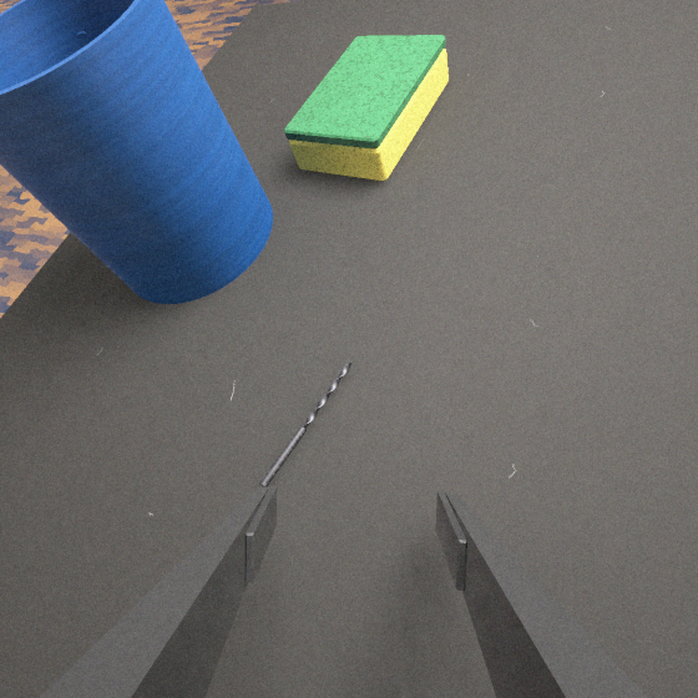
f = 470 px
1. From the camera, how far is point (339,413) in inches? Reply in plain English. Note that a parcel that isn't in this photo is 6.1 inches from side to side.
It's about 7.3 inches away.
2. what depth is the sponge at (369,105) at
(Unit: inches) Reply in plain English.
Somewhere near 9.5 inches.
